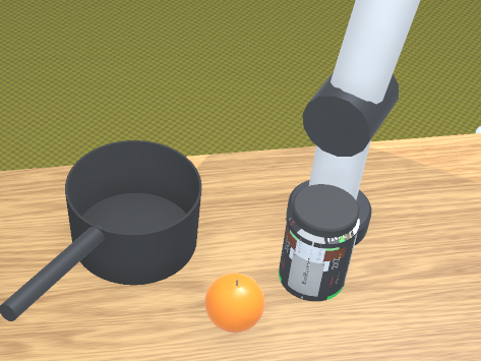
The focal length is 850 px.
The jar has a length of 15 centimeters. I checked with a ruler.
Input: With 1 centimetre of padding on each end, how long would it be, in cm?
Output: 17 centimetres
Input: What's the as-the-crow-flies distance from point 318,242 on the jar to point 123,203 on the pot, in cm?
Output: 31.8 centimetres
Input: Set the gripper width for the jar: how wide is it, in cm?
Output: 8.5 centimetres
